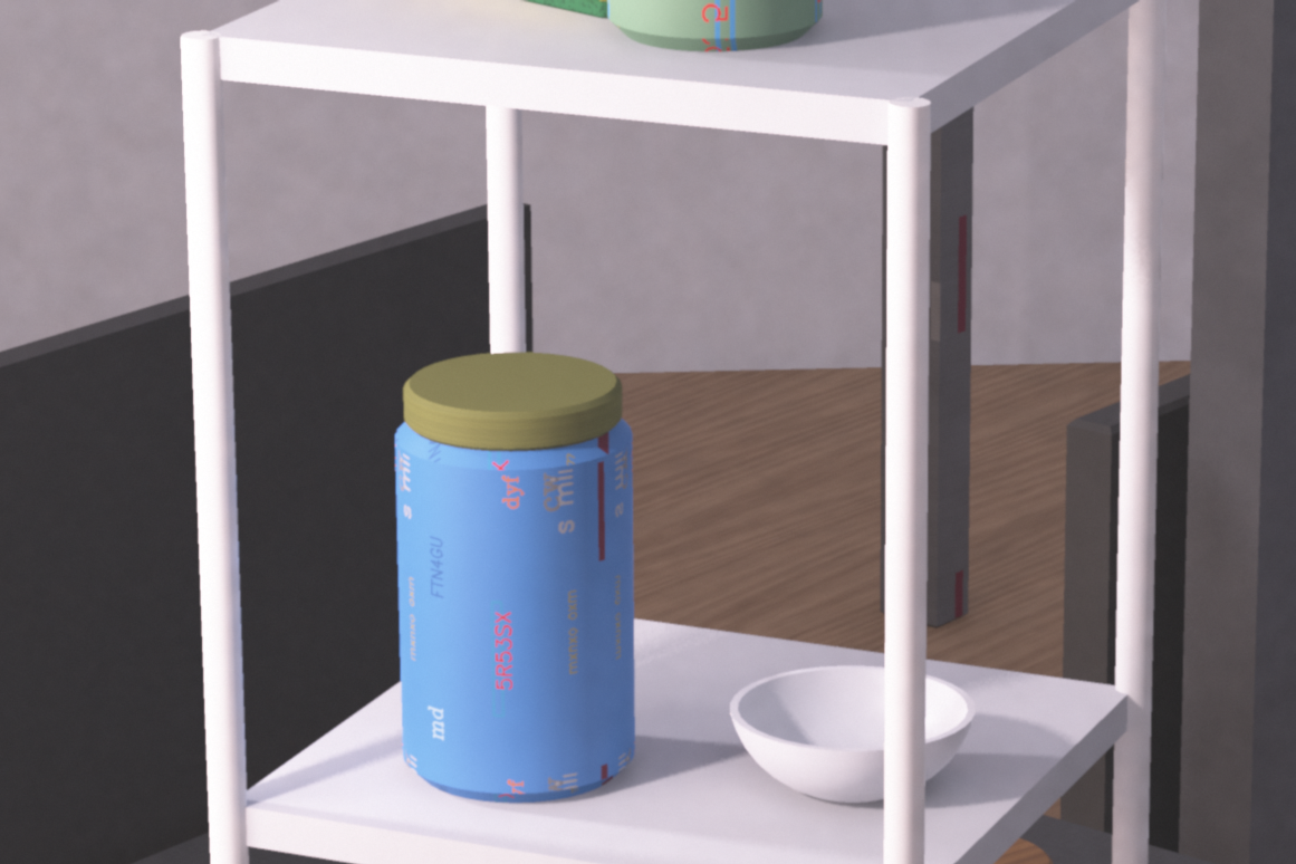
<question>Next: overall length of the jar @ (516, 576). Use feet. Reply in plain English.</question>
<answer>0.5 feet.</answer>
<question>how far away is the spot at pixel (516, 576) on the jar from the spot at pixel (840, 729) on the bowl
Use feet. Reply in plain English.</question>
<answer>I get 0.5 feet.</answer>
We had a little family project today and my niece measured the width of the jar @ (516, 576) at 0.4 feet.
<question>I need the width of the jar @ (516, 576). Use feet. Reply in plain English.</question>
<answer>0.4 feet</answer>
